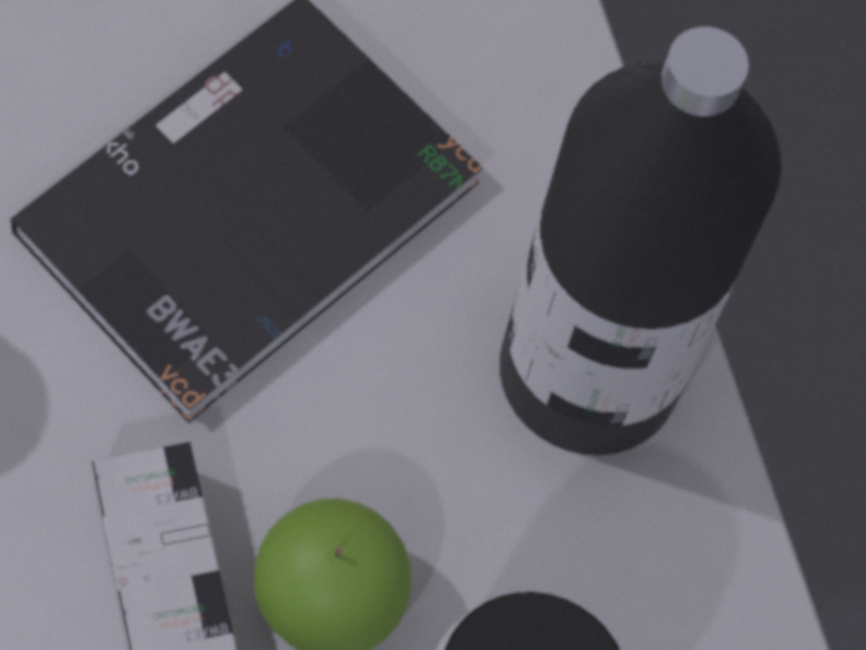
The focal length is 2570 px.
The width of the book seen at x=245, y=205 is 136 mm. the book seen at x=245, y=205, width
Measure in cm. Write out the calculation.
True span = 13.6 cm (your figure)
So the width is 13.6 cm.
